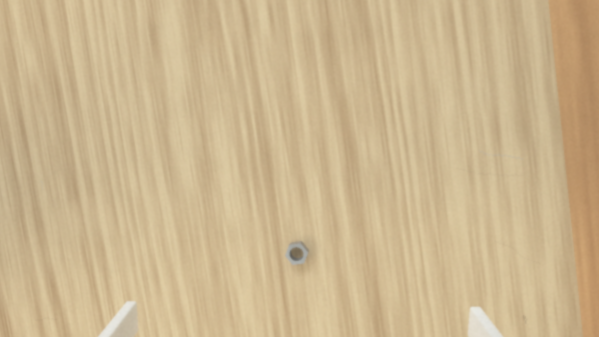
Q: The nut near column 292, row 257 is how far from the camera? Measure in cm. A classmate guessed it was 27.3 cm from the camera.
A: 21.6 cm
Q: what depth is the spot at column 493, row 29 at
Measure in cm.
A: 19.8 cm
